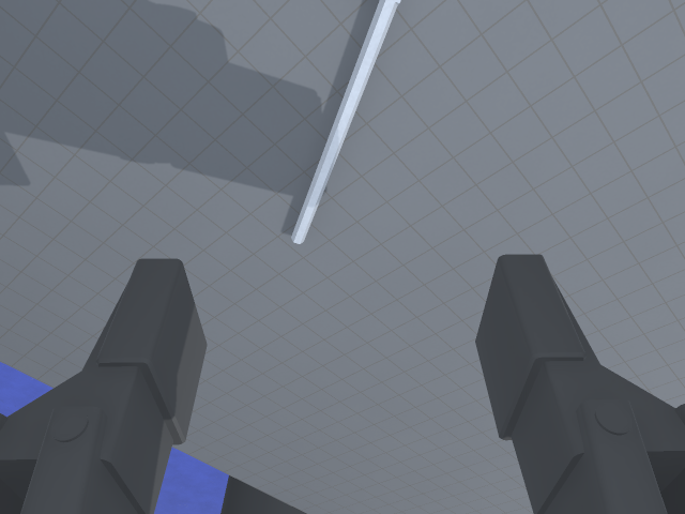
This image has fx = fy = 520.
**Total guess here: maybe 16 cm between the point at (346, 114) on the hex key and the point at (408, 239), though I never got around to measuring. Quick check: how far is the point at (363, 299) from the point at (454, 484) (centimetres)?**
12.9 cm

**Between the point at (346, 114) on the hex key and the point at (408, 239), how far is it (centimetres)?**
4.2 cm

